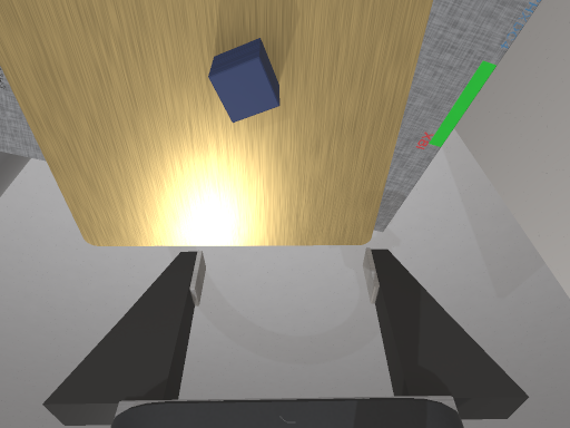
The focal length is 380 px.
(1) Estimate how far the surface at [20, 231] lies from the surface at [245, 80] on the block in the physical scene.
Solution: 163.5 centimetres
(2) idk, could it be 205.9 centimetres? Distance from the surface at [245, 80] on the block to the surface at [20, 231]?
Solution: 163.5 centimetres
